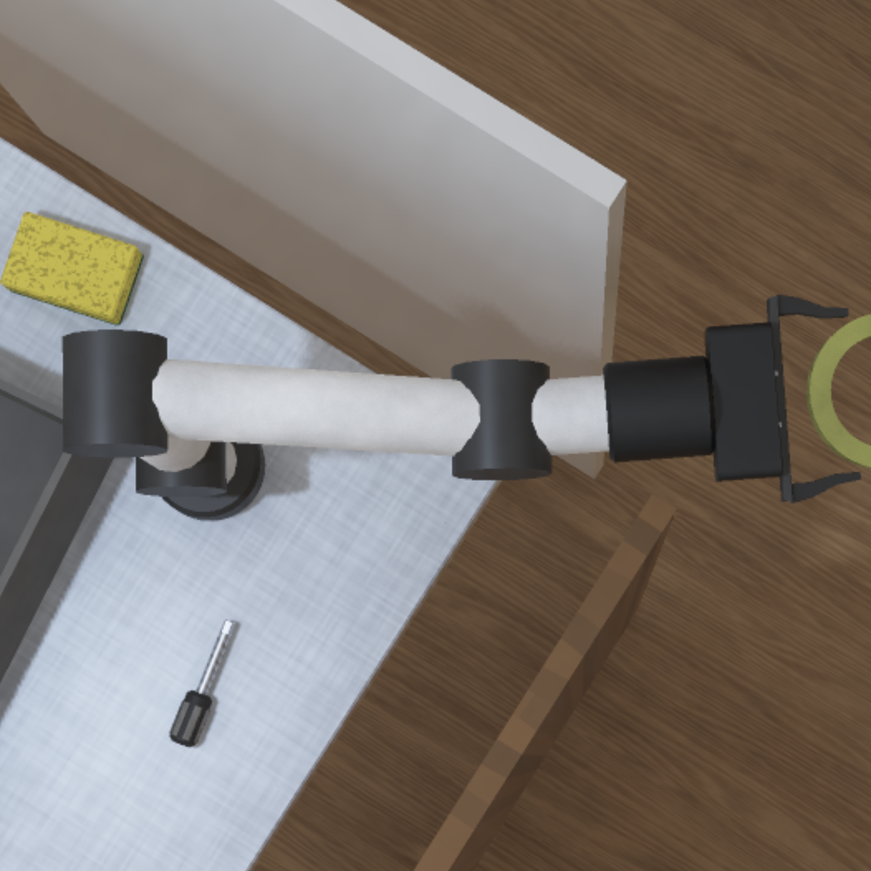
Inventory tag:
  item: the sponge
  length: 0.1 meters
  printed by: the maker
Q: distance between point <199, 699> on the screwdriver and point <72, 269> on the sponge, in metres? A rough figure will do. 0.4
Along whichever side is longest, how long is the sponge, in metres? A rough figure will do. 0.1
